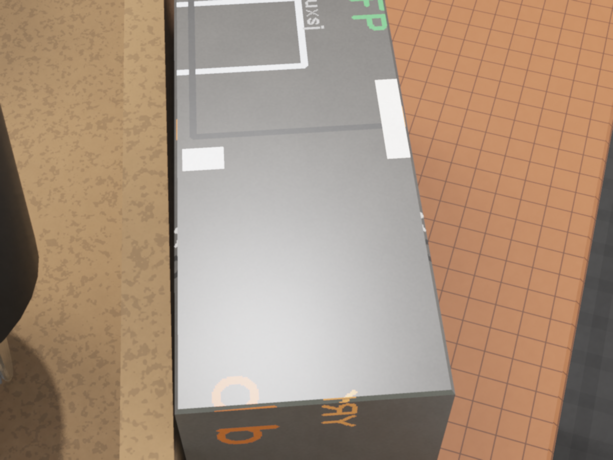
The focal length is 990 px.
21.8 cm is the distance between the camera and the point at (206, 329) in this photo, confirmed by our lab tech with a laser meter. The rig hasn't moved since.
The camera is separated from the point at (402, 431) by 22.3 cm.
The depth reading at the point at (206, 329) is 21.8 cm.
